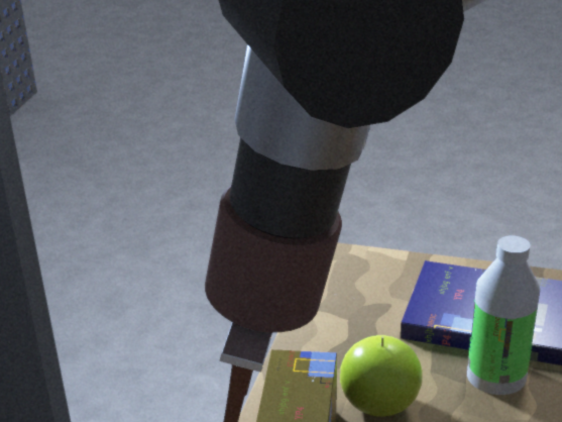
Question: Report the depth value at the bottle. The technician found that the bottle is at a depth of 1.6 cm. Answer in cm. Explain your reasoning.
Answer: 1.6 cm can't be right, so I'll go by the picture.
Physical span ~ 5.8 cm
Edge pixels: (475, 311), (535, 319)
Span in the image = sqrt((535 - 475)**2 + (319 - 311)**2) = 61 px
Focal length ~ 1030 px
Depth = focal length * physical span / span in the image = 1030 * 5.8 / 61 = 97.9 cm
